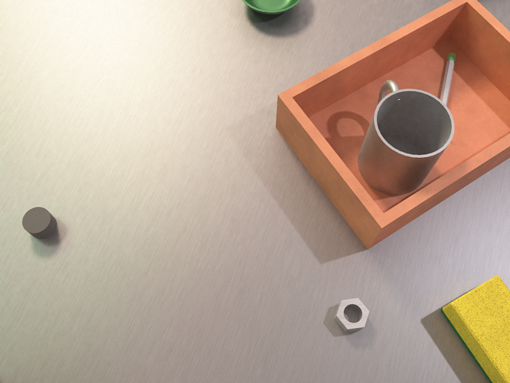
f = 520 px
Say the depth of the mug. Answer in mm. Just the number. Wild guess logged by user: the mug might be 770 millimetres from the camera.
661
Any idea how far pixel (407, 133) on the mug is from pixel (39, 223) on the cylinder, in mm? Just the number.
464
